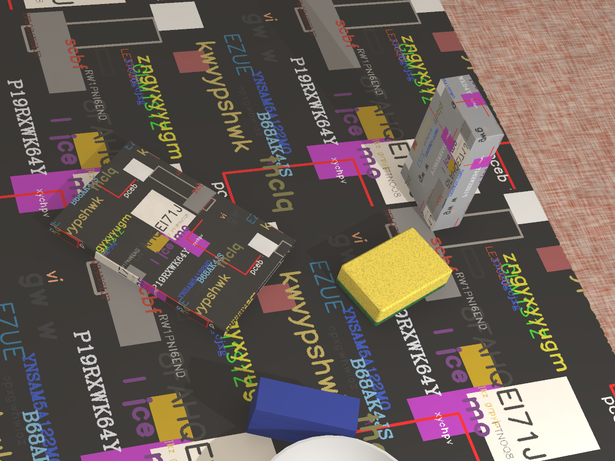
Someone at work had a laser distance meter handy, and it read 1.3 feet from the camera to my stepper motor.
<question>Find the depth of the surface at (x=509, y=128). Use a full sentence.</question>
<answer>The surface at (x=509, y=128) is at a depth of 9 feet.</answer>
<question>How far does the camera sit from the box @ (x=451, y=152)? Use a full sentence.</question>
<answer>The z-distance from the camera to the box @ (x=451, y=152) is 5.3 feet.</answer>
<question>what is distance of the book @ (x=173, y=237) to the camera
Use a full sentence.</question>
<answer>The distance between the lens and the book @ (x=173, y=237) is 5.2 feet.</answer>
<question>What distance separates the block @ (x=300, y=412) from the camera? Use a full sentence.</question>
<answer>Seen from the camera, the block @ (x=300, y=412) lies at a depth of 4.8 feet.</answer>
